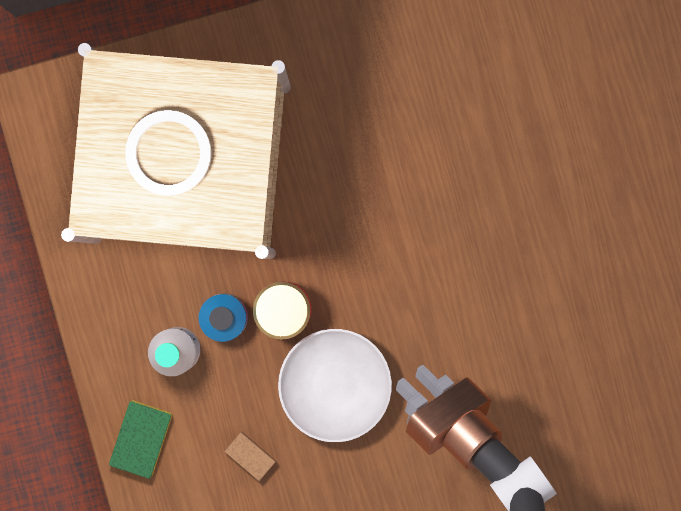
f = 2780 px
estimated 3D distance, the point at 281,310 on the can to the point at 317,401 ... 0.17 meters
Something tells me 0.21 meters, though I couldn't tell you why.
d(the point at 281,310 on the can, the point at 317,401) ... 0.17 meters
